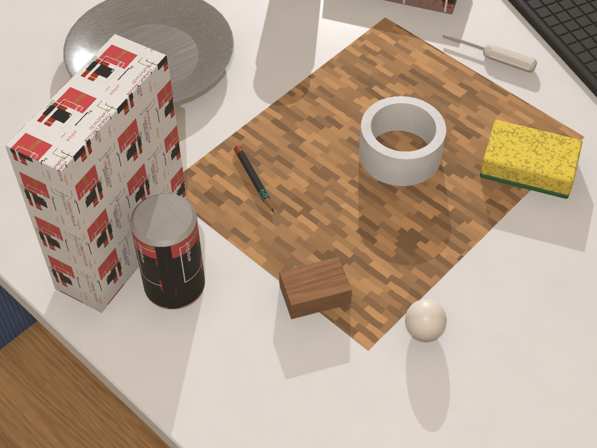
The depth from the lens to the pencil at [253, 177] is 115.5 cm.
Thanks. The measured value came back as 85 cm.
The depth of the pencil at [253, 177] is 85 cm.
